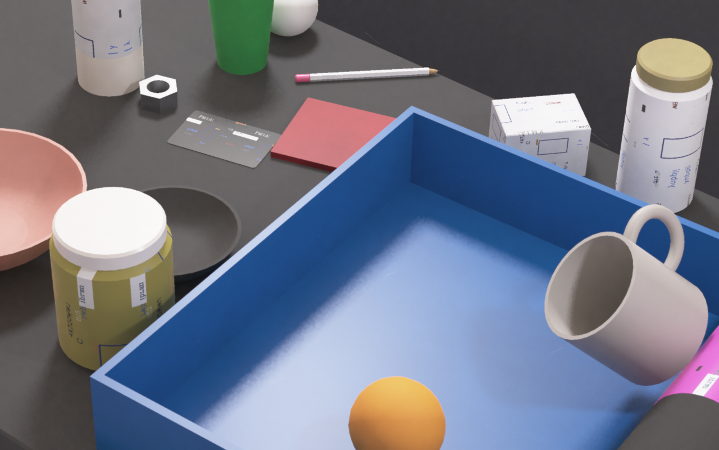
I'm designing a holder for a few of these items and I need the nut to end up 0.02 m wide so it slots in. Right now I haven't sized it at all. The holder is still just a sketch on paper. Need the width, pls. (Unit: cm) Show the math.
Depth: about 162.7 cm
Edge pixels: (140, 95), (176, 92)
Apparent span = sqrt((176 - 140)^2 + (95 - 92)^2) = 36 px
Focal length: about 1850 px
Physical span = depth * apparent span / focal length = 162.7 * 36 / 1850 = 3.2 cm
